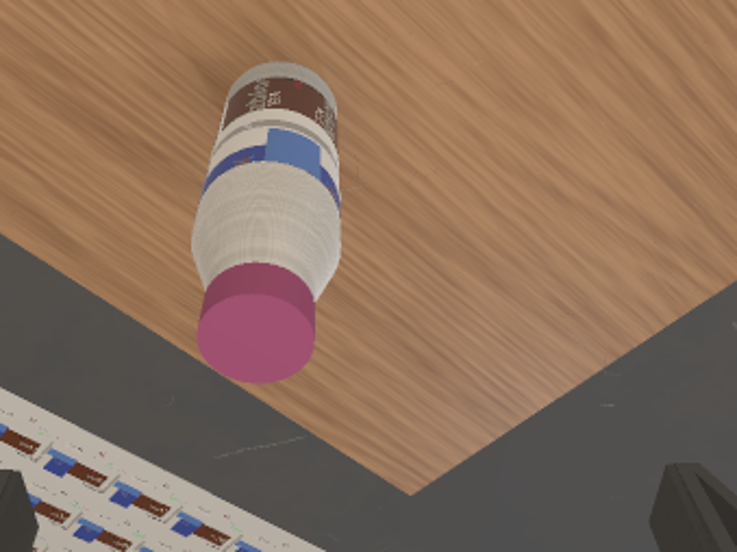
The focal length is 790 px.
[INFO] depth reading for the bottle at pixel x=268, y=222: 213 mm
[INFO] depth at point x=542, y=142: 320 mm
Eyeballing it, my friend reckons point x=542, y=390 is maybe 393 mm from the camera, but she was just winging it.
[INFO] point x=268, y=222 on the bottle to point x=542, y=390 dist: 232 mm
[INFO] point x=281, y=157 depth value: 233 mm
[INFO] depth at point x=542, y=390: 404 mm
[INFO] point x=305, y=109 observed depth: 265 mm
